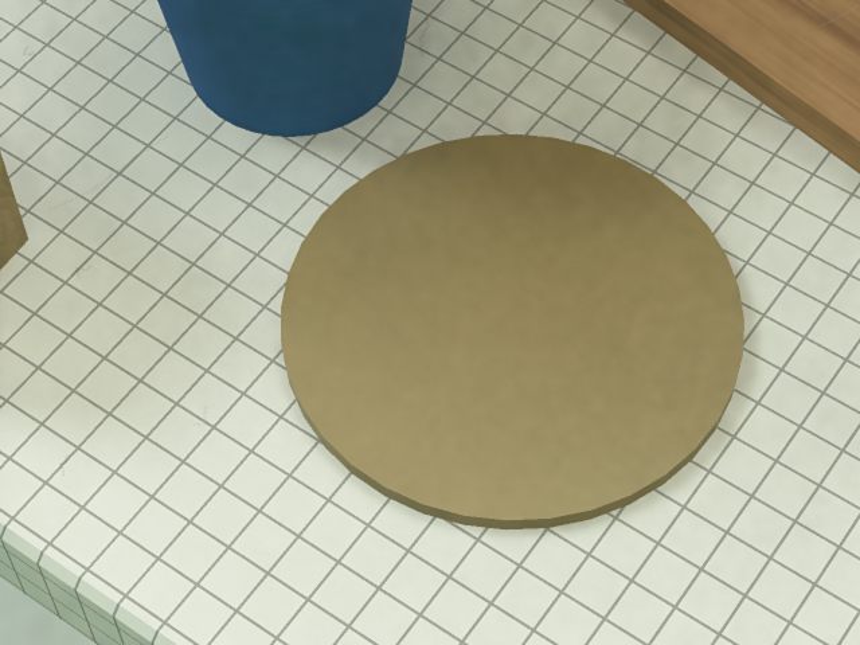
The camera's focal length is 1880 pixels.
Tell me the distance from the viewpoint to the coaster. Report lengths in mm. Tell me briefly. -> 393mm, roughly.
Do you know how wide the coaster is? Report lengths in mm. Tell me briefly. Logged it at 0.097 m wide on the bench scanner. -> 97mm
